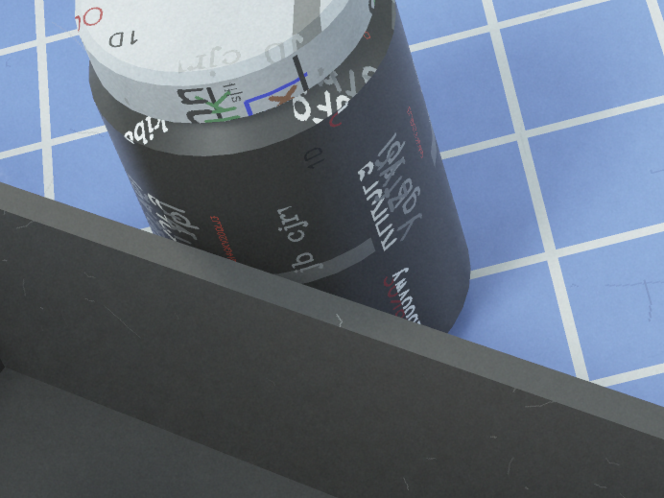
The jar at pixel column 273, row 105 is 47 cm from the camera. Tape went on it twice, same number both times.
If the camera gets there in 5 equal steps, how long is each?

It works out to 9.4 cm.

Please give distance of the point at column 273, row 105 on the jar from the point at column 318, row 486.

I get 9.9 cm.

